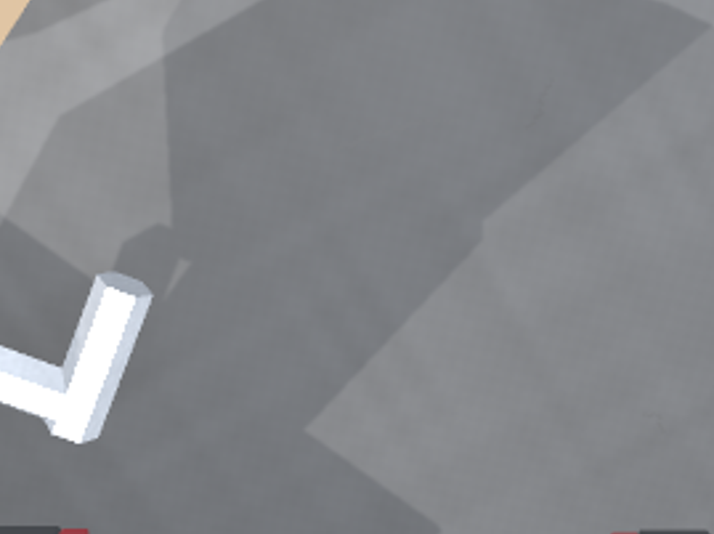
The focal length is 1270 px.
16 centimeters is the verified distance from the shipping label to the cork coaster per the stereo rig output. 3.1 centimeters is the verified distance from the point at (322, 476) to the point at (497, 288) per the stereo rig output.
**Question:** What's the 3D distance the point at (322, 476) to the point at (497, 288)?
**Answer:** 3.1 centimeters

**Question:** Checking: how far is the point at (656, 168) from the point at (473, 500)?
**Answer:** roughly 4.5 centimeters

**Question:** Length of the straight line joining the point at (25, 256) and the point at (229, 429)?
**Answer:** roughly 3.1 centimeters

